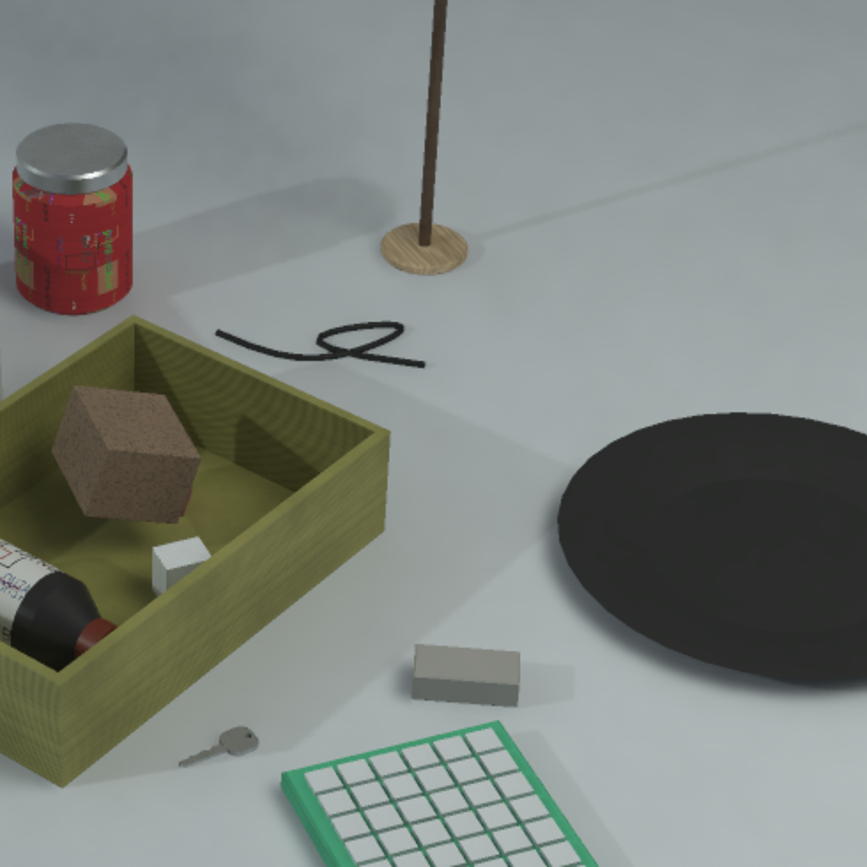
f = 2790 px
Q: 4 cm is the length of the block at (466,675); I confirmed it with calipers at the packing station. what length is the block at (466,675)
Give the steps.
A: Actual size = 4.0 cm (as stated)
Answer: 4.0 cm
